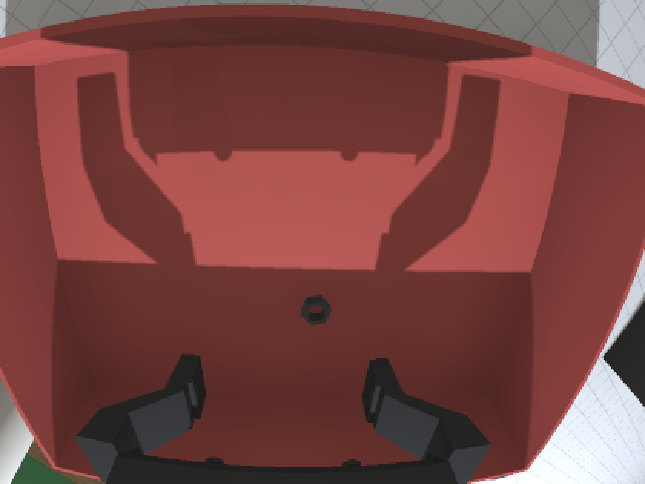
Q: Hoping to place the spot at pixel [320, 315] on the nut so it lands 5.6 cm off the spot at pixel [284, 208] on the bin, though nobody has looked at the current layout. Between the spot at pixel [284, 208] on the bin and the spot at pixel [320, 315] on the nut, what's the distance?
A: Roughly 4.4 cm
